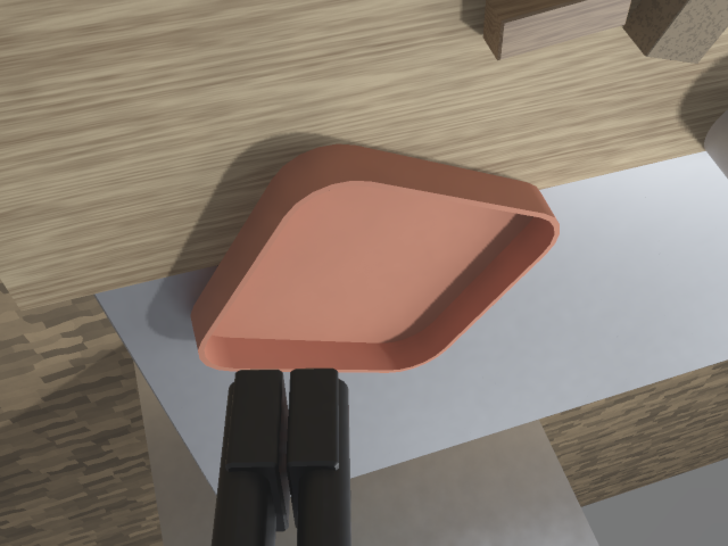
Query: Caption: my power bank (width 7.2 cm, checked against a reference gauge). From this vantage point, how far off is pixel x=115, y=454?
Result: About 222.8 cm
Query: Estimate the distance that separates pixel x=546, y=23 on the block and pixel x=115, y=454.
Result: About 207.4 cm
